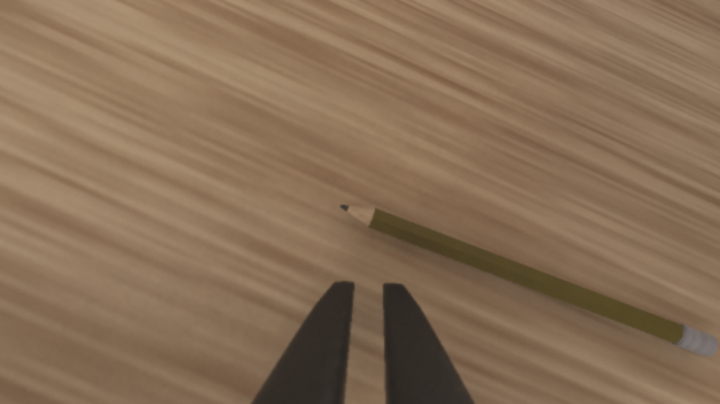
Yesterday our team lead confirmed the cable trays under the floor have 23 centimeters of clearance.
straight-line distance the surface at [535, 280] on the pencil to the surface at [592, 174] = 6 centimeters.
